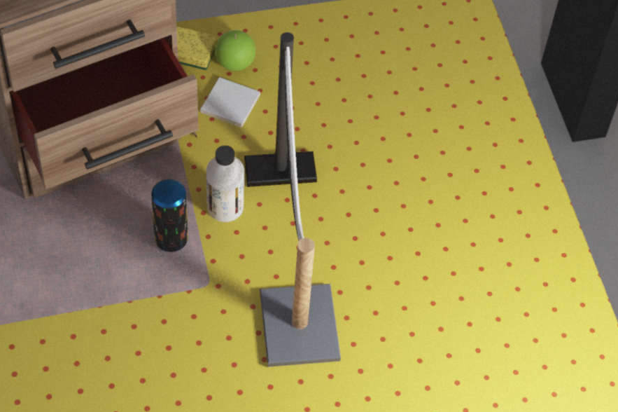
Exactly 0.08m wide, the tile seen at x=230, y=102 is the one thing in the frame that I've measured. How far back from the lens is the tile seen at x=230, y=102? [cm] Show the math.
Real size ≈ 8.0 cm, as given
Opposite edges: (209, 94), (251, 109)
Apparent size = √((251 − 209)² + (109 − 94)²) = 45 px
Focal length ≈ 1410 px
Depth = focal length × real size / apparent size = 1410 × 8.0 / 45 = 250.7 cm
